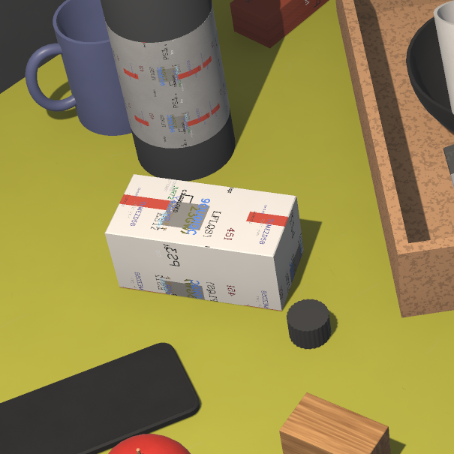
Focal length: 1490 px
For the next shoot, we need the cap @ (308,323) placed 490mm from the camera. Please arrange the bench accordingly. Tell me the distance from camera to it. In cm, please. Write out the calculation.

Physical size: about 3.2 cm
Endpoints: (288, 327), (329, 320)
Size in pixels = sqrt((329 - 288)^2 + (327 - 320)^2) = 42 px
Distance = focal length * physical size / size in pixels = 1490 * 3.2 / 42 = 113.5 cm
